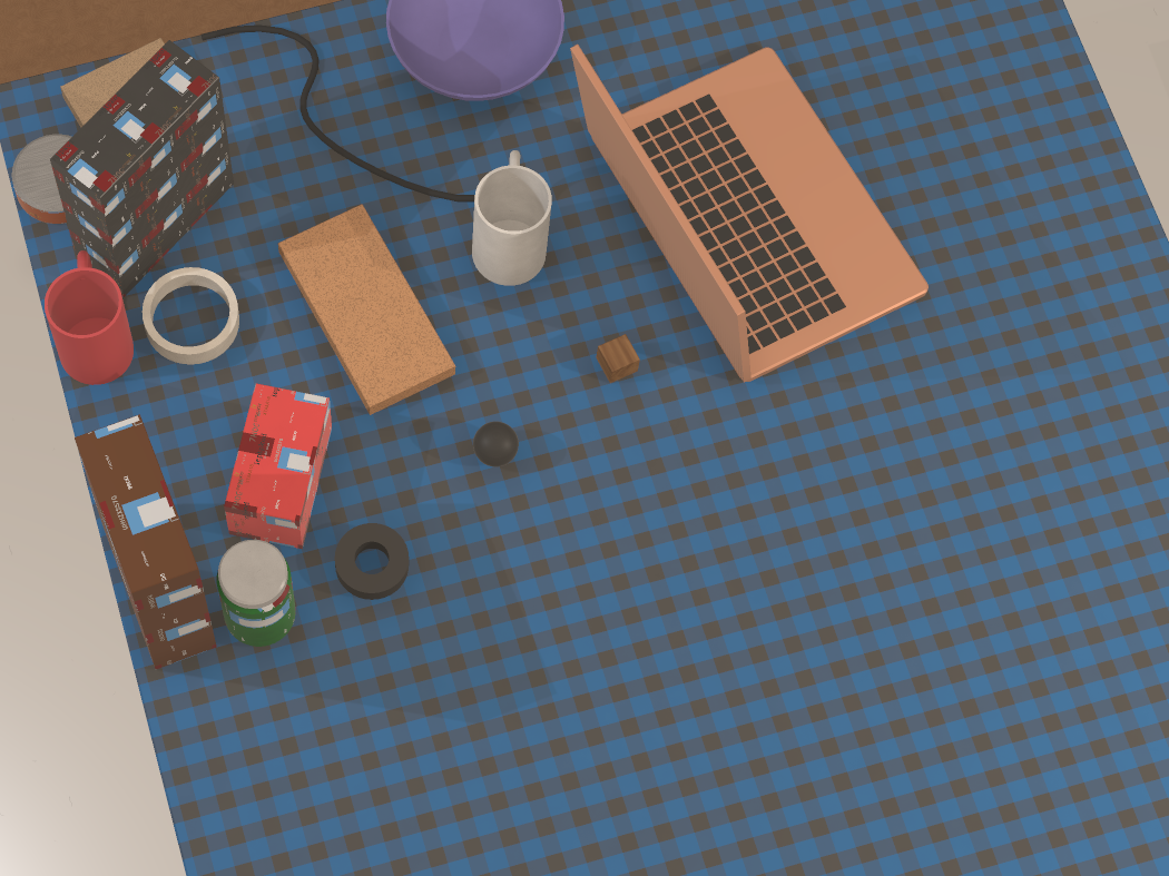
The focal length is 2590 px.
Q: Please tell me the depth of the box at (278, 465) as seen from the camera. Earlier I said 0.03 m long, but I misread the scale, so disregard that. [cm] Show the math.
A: Actual size ≈ 14.0 cm
Endpoints: (260, 539), (296, 392)
Size in the image = √((296 − 260)² + (539 − 392)²) = 151 px
Depth = focal length × actual size / size in the image = 2590 × 14.0 / 151 = 240.1 cm
